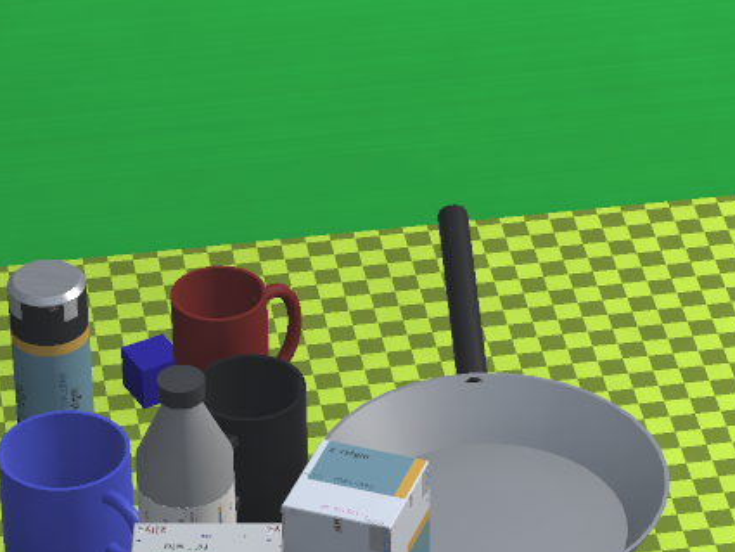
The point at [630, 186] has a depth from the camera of 3.3 meters.
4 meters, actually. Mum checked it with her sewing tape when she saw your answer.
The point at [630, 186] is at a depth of 4 meters.
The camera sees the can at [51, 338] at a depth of 3.5 meters.
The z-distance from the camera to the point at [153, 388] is 3.6 meters.
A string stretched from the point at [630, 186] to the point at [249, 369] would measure 0.6 meters.
